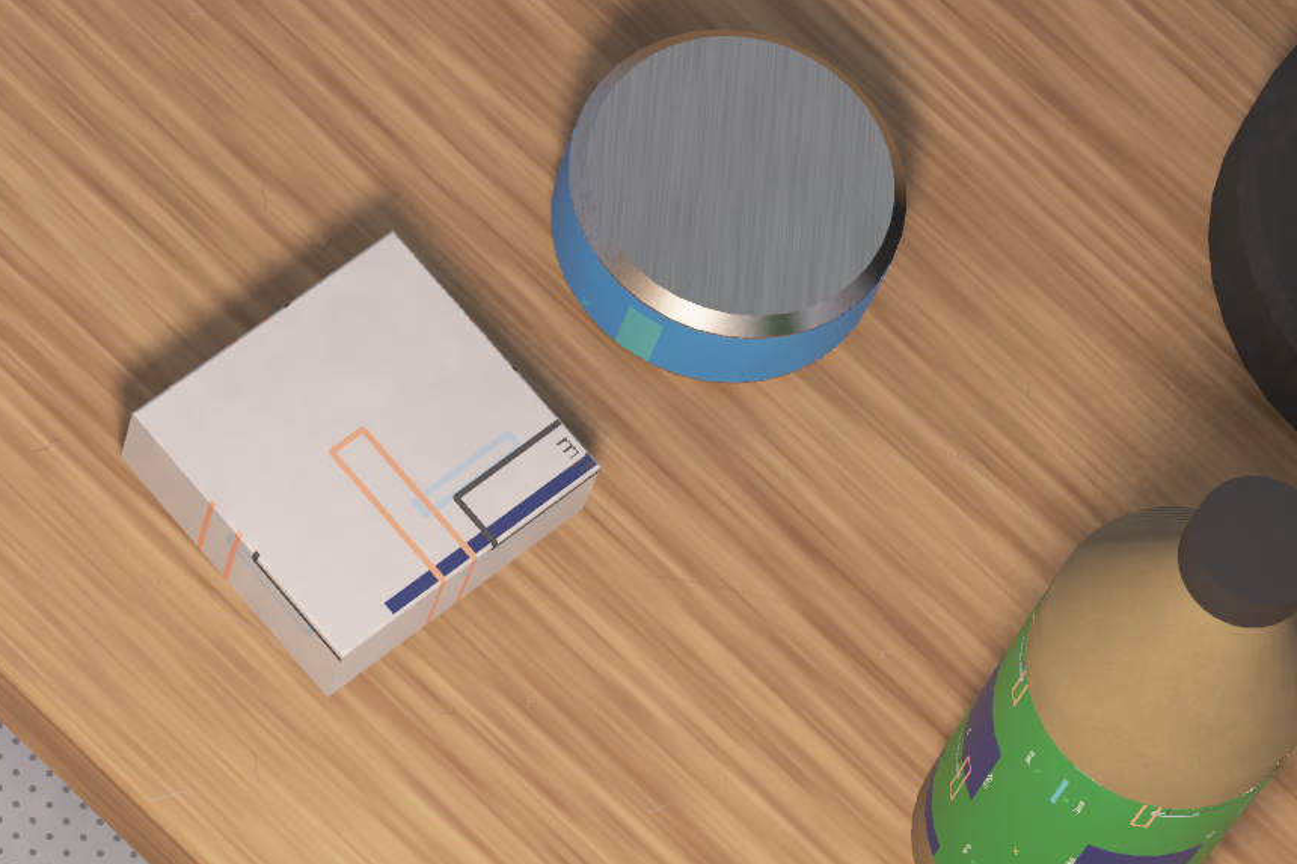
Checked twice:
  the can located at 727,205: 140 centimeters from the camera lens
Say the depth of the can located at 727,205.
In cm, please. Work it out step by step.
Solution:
Depth ≈ 140.0 cm (given)
So the depth is 140.0 cm.
